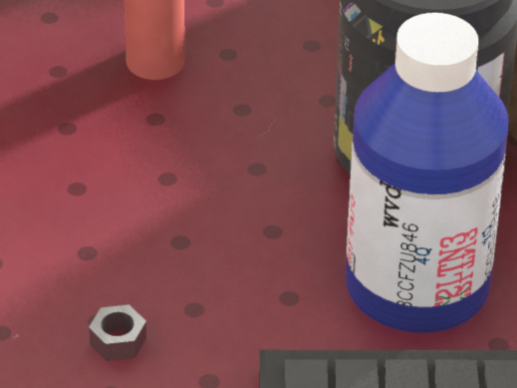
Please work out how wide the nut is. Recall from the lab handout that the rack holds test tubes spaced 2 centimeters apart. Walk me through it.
Distance from the camera: about 86.9 cm
Opposite edges: (90, 334), (146, 331)
Apparent size = sqrt((146 - 90)^2 + (334 - 331)^2) = 56 px
Focal length: about 2240 px
Real size = distance from the camera * apparent size / focal length = 86.9 * 56 / 2240 = 2.2 cm
